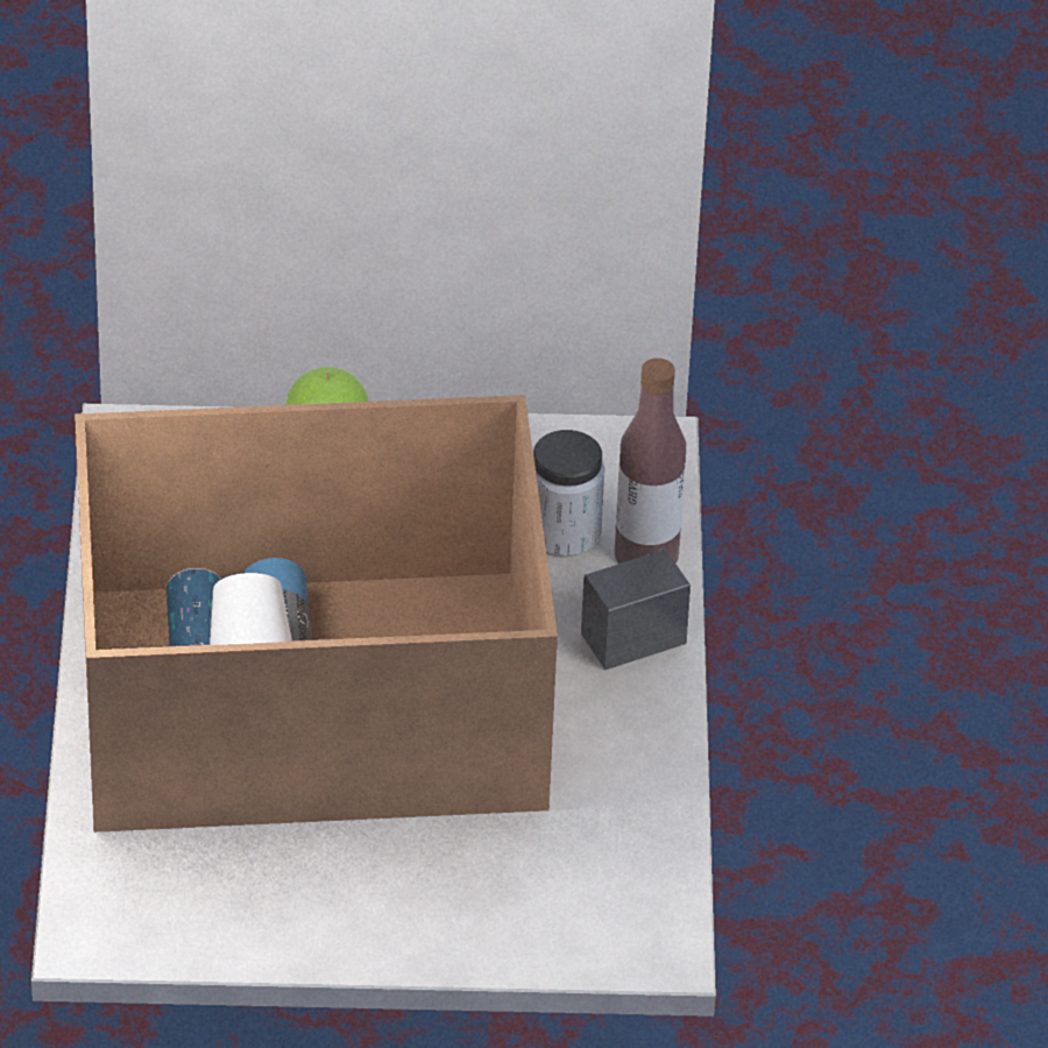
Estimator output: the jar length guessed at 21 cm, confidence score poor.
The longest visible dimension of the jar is 12 cm.
